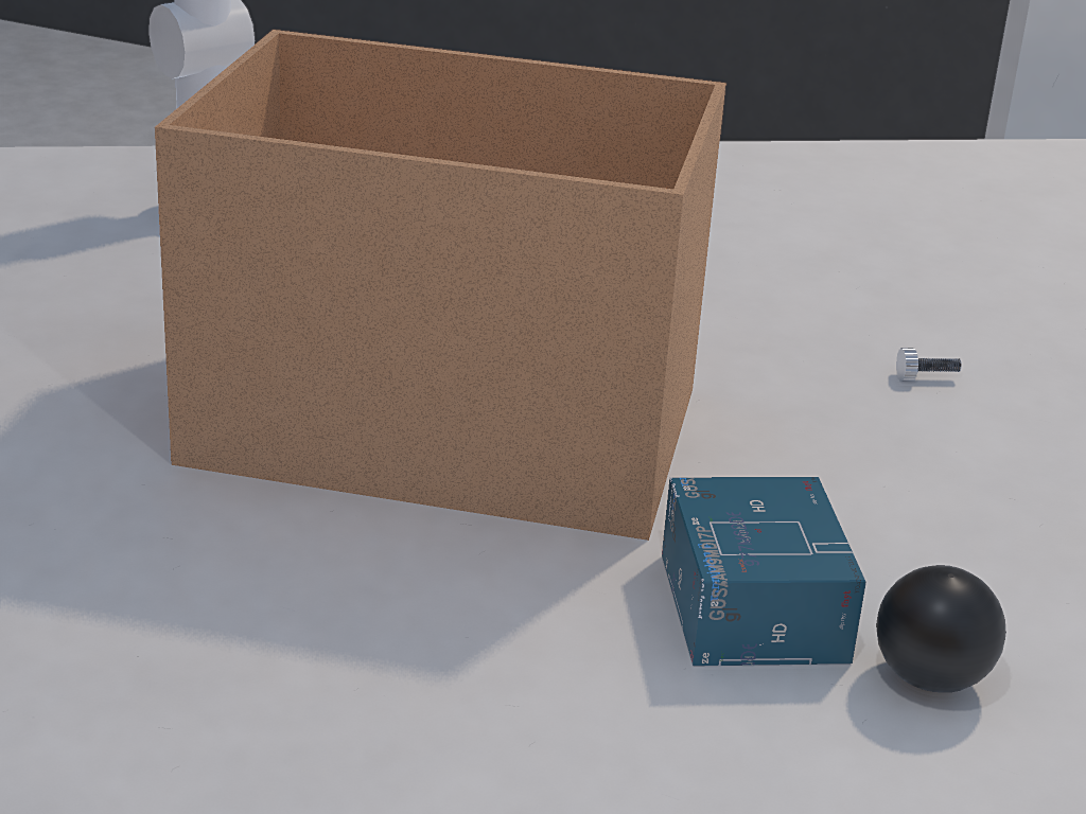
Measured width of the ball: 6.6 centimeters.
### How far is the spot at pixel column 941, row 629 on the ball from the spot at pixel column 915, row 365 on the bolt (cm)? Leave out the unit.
37.7

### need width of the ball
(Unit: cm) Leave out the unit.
6.6

